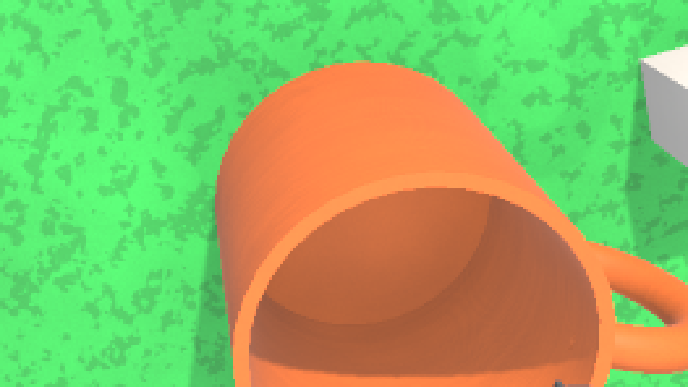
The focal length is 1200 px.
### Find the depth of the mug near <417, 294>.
about 325 mm

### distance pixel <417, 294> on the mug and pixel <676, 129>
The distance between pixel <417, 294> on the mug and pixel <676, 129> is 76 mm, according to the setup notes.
76 mm

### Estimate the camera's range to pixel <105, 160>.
about 305 mm

